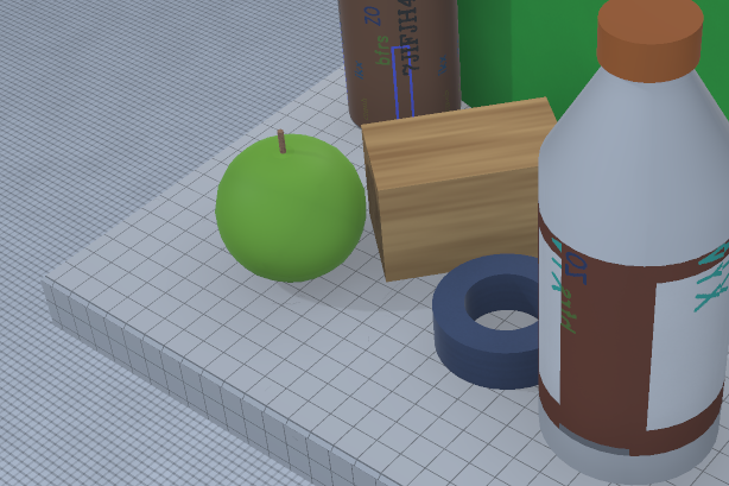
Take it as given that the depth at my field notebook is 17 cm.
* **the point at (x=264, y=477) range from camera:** 143.5 cm.
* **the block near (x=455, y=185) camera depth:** 57.3 cm.
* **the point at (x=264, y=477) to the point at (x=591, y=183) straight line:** 104.2 cm.
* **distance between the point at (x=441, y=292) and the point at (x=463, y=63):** 15.6 cm.
